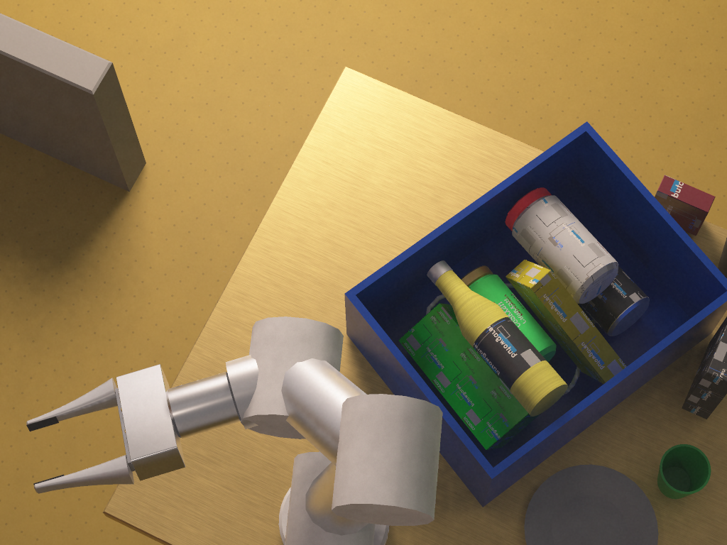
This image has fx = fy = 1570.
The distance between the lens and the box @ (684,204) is 2.12 meters.
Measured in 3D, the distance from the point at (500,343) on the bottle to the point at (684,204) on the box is 0.36 meters.
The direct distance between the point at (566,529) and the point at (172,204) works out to 1.16 meters.
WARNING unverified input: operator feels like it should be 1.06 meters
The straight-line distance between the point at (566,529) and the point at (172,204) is 1.16 meters.
